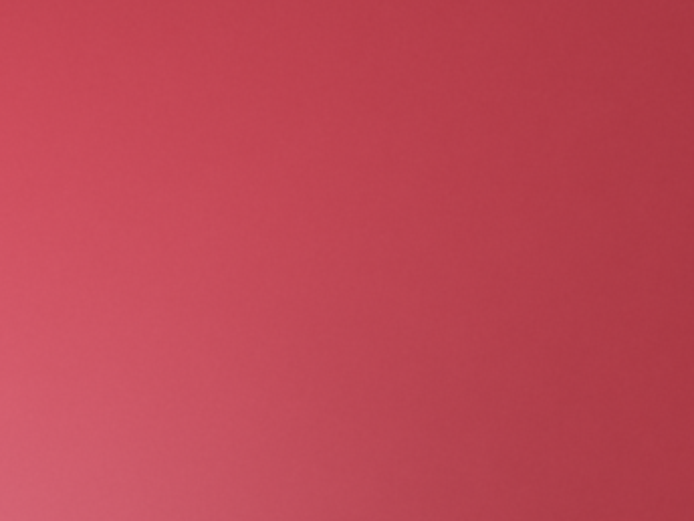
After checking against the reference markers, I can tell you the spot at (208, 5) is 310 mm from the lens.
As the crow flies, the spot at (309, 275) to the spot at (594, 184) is 84 mm.
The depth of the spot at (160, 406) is 223 mm.
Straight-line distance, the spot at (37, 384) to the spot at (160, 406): 54 mm.
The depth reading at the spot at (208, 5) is 310 mm.
